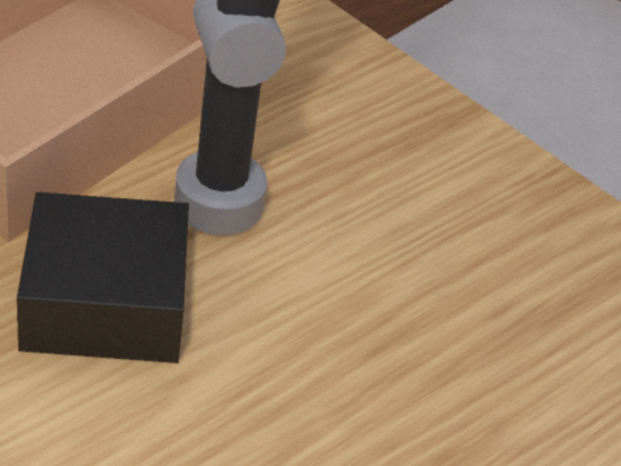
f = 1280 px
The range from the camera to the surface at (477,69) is 187.7cm.
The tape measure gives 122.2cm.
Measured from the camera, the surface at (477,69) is 122.2cm away.
